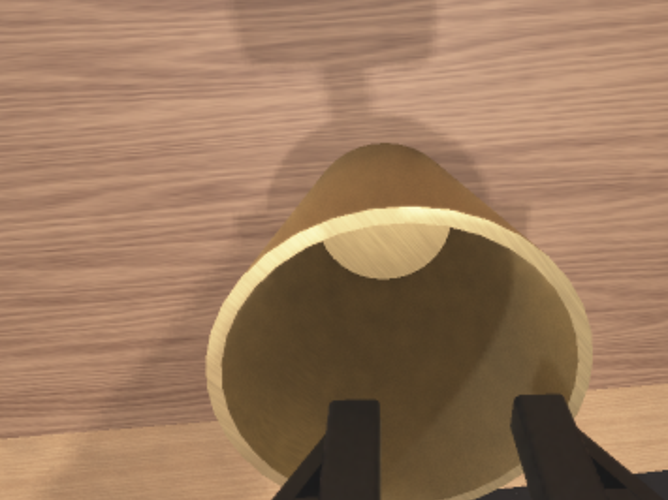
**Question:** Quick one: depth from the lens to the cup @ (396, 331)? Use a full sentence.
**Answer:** The cup @ (396, 331) sits 168 millimeters from the camera.

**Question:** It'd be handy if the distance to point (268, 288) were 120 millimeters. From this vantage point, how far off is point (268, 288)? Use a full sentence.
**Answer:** In camera coordinates, point (268, 288) has a depth of 129 millimeters.

